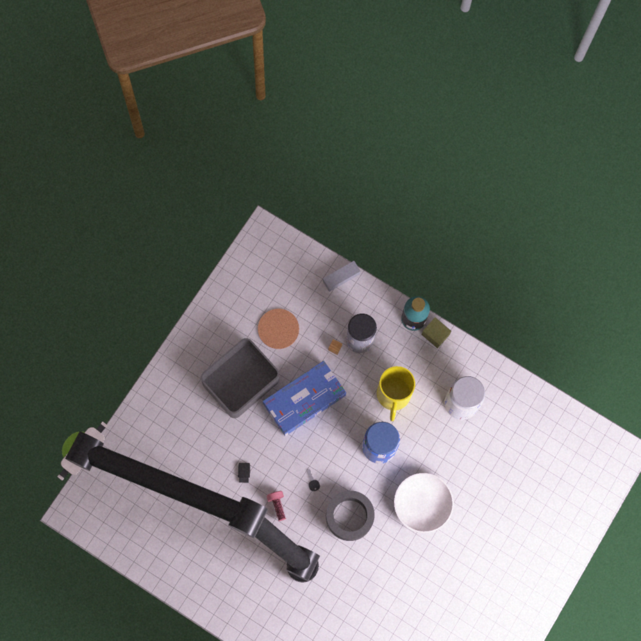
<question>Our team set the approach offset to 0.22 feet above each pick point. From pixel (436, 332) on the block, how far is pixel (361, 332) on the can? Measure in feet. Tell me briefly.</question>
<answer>0.7 feet or so.</answer>
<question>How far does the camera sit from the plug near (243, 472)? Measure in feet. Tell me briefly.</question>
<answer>Looks like 9.8 feet.</answer>
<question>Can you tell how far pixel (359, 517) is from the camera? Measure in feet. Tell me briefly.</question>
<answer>Estimated at 9.8 feet.</answer>
